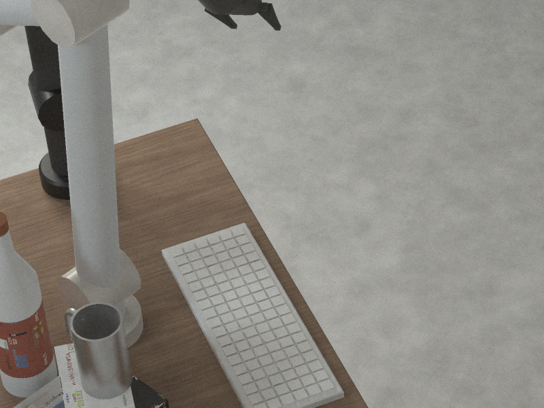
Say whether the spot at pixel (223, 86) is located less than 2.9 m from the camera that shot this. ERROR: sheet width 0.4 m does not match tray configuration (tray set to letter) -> No
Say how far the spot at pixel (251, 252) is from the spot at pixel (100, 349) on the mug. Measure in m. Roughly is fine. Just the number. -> 0.5
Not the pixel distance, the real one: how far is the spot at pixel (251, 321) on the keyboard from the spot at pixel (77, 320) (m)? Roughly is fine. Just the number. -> 0.4
